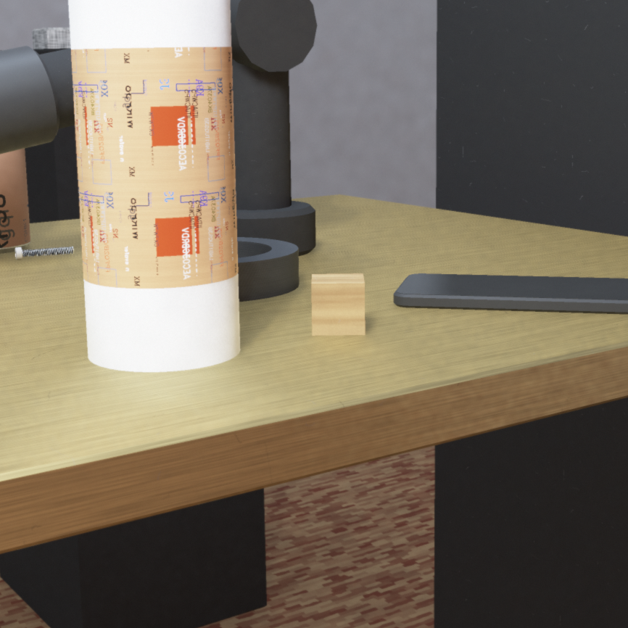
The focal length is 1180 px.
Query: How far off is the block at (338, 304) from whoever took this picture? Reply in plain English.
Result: The depth is 622 millimeters.
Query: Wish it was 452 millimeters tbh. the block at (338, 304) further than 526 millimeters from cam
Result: Yes
